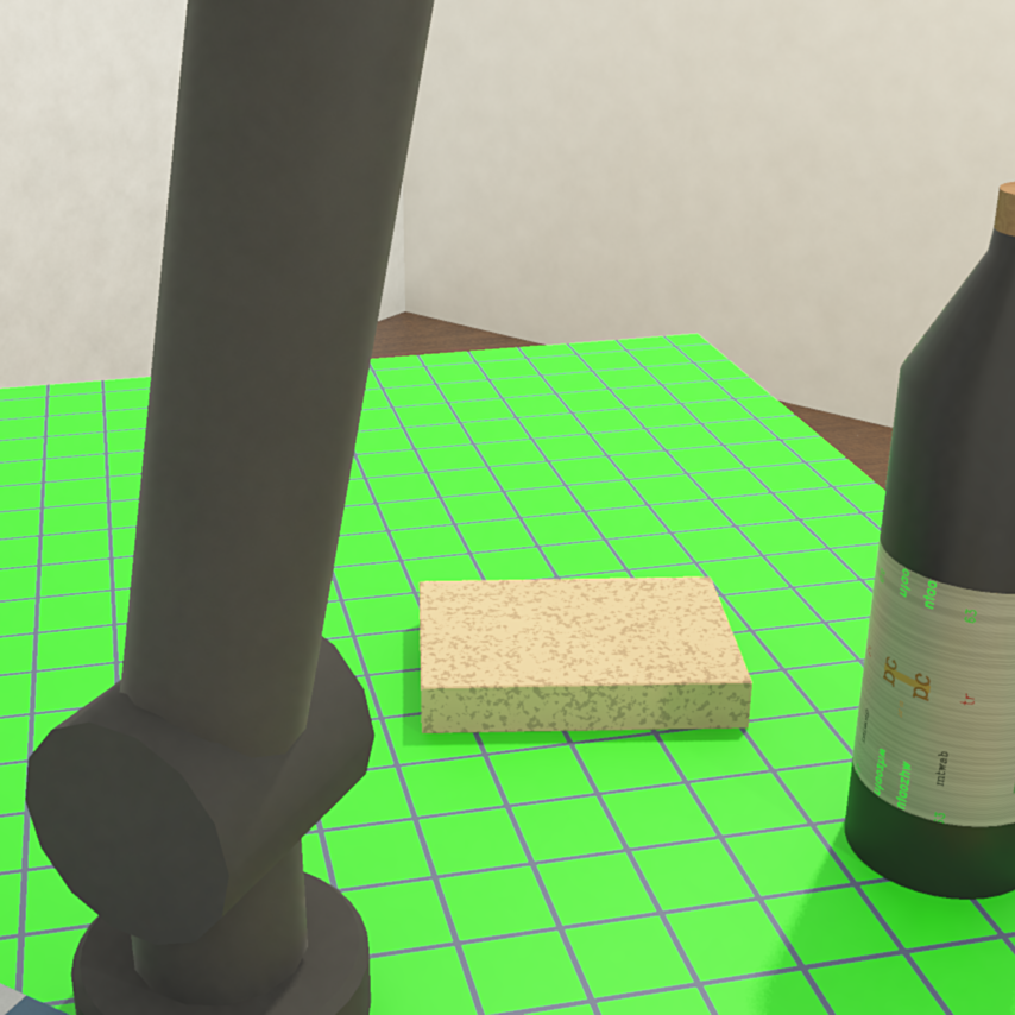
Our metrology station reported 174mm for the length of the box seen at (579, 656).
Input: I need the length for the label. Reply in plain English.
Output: It's 174mm long.
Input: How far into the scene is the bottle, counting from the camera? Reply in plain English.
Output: The depth is 627mm.
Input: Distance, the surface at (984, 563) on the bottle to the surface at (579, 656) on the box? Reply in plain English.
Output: Straight line: 262mm.
